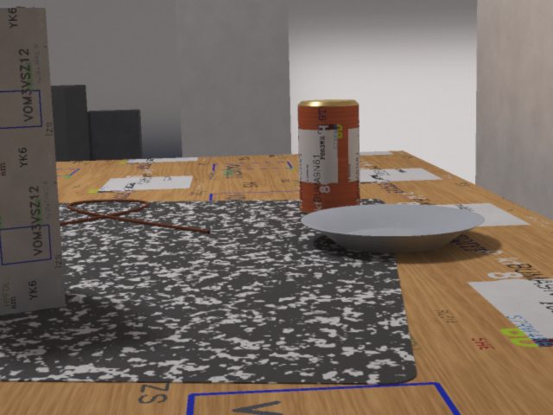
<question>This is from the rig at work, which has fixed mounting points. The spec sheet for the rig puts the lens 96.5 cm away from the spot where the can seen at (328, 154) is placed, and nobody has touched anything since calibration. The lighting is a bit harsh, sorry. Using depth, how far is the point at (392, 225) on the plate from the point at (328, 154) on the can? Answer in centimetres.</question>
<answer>12.5 cm.</answer>
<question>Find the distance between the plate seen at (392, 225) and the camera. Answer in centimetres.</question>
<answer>88.8 cm.</answer>
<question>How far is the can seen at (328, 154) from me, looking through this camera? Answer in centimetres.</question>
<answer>96.5 cm.</answer>
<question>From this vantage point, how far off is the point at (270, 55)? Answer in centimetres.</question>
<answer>326.8 cm.</answer>
